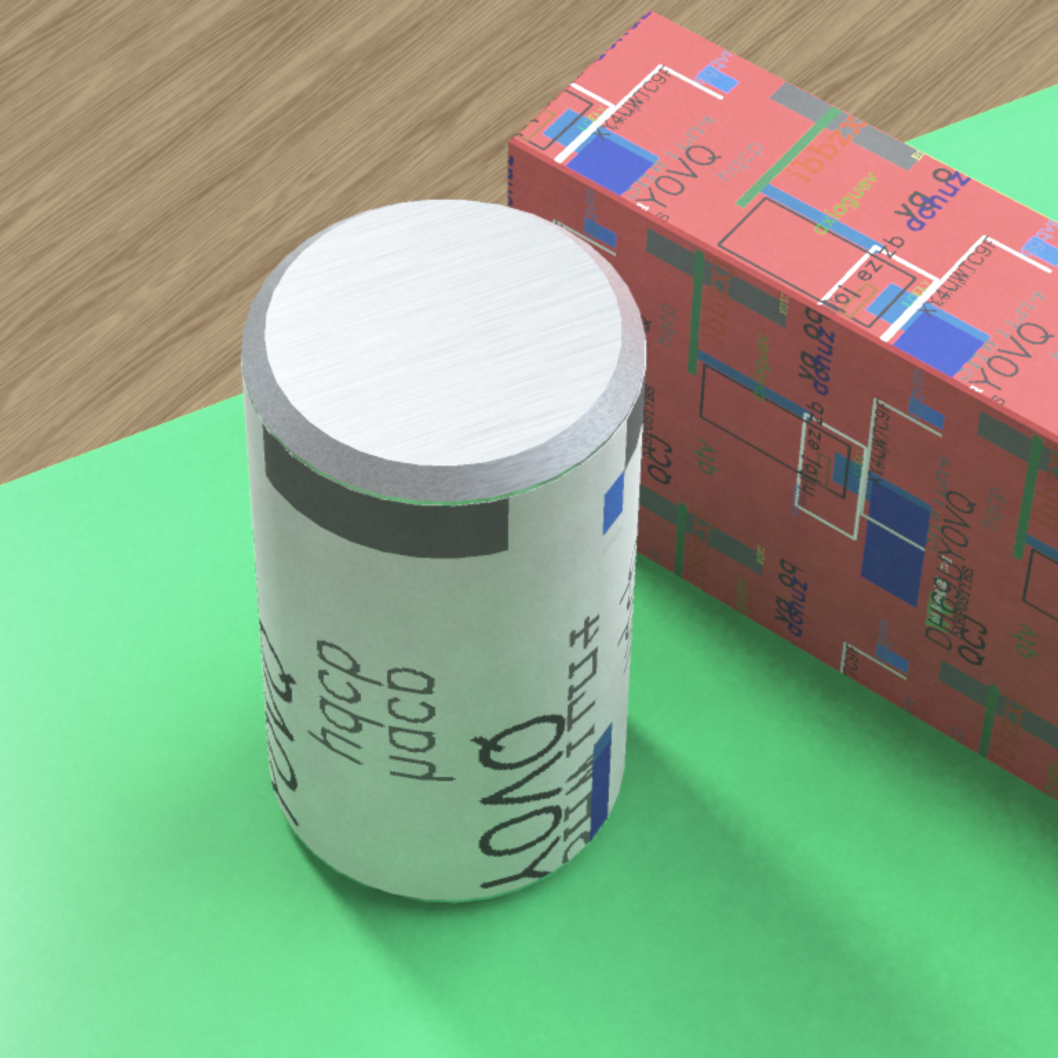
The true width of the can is 6 centimetres.
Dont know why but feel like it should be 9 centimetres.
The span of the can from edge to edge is 6 centimetres.
